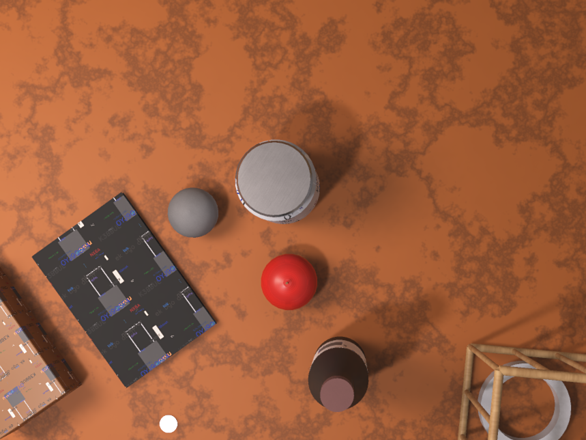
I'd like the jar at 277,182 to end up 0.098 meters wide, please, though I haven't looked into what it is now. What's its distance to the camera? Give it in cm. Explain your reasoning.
Physical size ≈ 8.0 cm
Opposite edges: (239, 198), (314, 166)
Size in pixels = √((314 − 239)² + (198 − 166)²) = 82 px
Focal length ≈ 900 px
Depth = focal length × physical size / size in pixels = 900 × 8.0 / 82 = 87.8 cm
